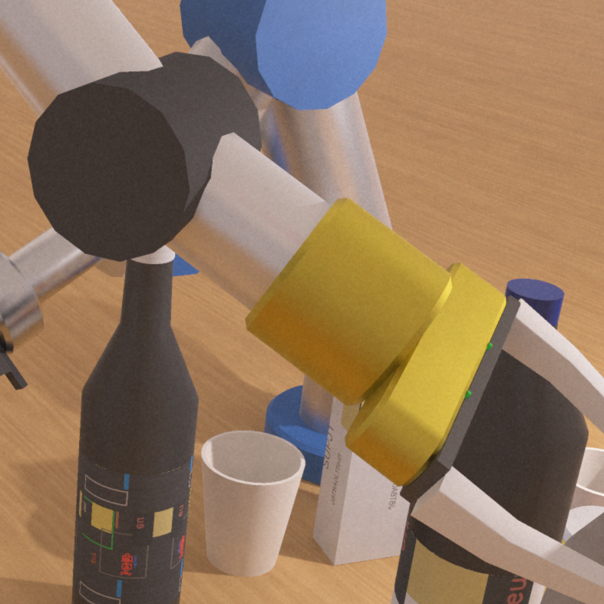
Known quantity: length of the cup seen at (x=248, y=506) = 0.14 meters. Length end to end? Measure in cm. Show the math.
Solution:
Actual size = 14.0 cm, as given
Answer: 14.0 cm
